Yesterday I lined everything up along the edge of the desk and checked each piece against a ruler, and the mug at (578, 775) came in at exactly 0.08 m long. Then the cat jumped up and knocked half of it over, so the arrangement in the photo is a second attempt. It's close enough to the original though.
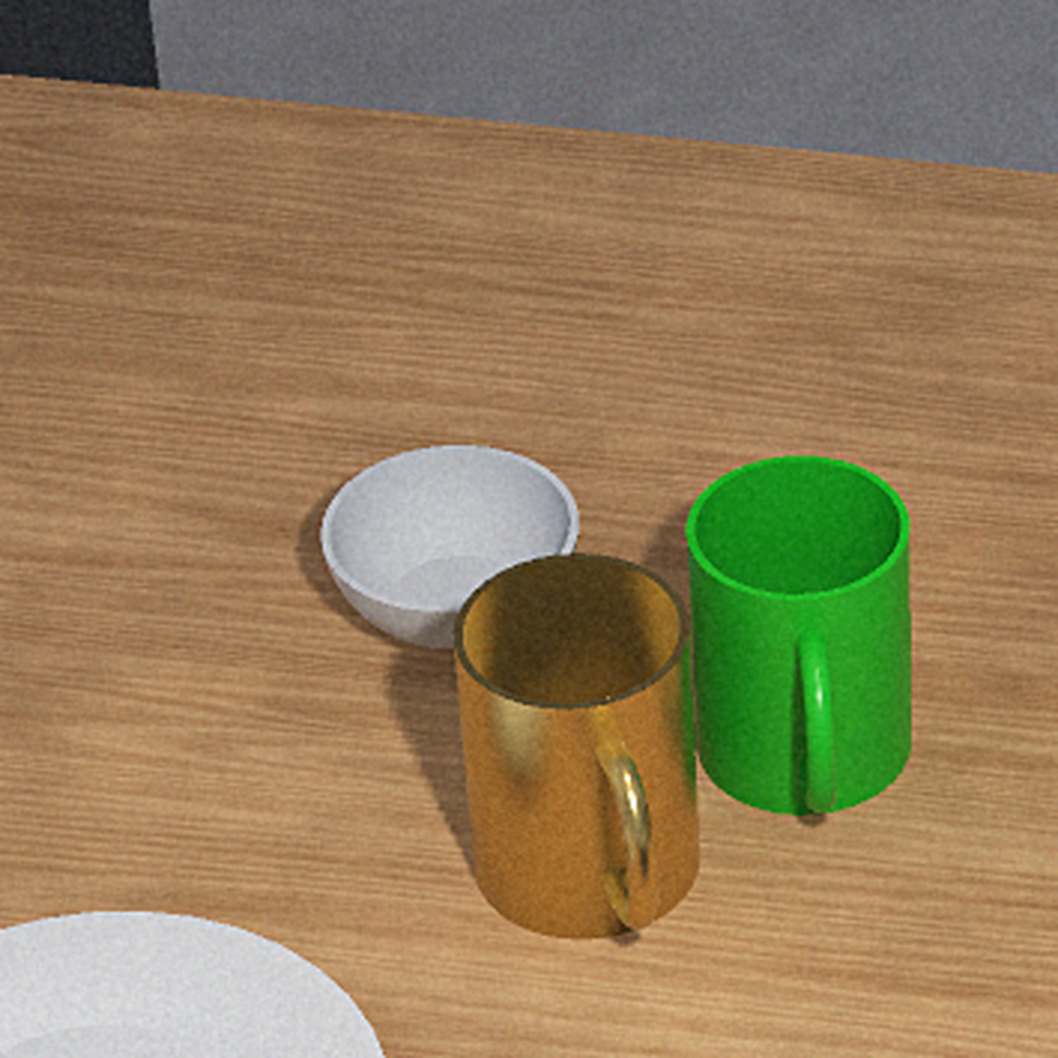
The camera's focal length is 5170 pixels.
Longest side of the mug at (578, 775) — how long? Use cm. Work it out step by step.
Physical size ≈ 8.0 cm (as stated)
So the length is 8.0 cm.
